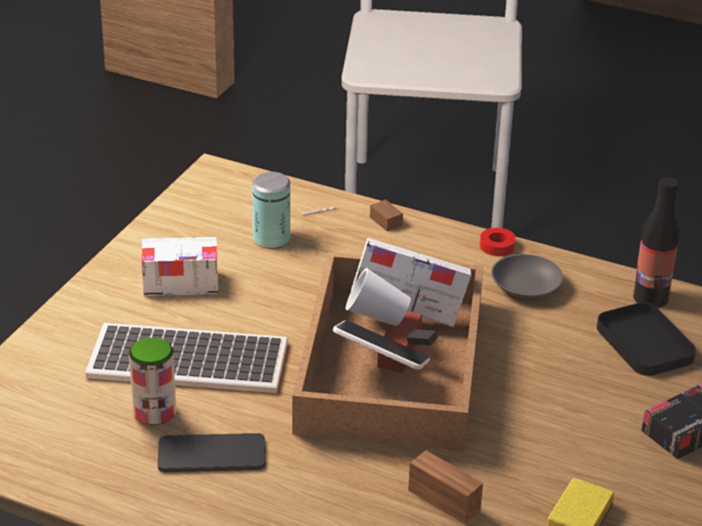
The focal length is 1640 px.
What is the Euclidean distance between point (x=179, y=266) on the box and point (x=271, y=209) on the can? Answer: About 20 cm.
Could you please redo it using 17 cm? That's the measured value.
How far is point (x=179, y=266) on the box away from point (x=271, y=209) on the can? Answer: 17 cm.
